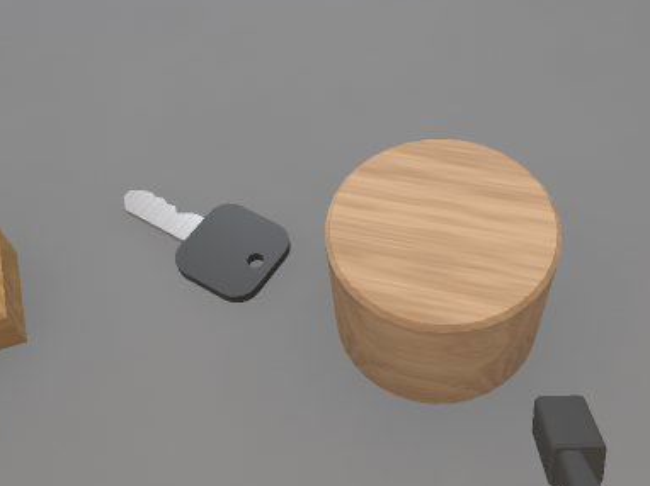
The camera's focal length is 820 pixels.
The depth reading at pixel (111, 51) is 25 centimeters.
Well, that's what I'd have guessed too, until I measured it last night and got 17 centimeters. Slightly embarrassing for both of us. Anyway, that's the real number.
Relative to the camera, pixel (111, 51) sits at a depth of 17 centimeters.
